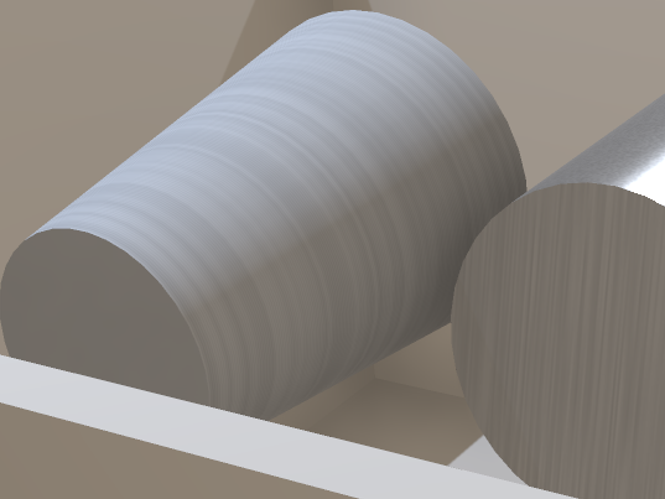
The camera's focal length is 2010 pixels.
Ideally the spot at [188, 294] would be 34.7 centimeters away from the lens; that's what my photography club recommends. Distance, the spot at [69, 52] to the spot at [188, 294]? The segment joining the spot at [69, 52] and the spot at [188, 294] has a length of 19.4 centimeters.
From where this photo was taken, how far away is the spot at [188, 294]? Along the camera's viewing axis, the spot at [188, 294] is 31.7 centimeters out.
